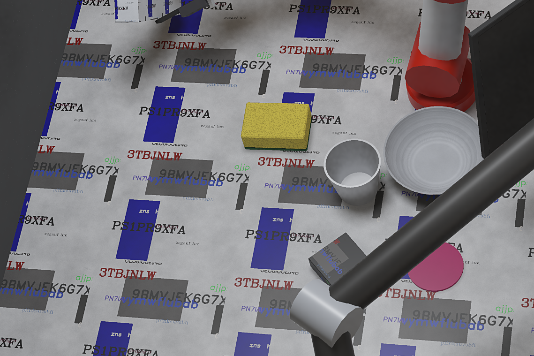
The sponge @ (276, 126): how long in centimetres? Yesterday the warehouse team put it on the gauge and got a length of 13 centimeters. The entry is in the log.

13 centimeters.

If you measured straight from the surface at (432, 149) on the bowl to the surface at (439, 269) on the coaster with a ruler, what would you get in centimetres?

Approx. 26 centimeters.

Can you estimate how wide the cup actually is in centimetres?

Approx. 11 centimeters.

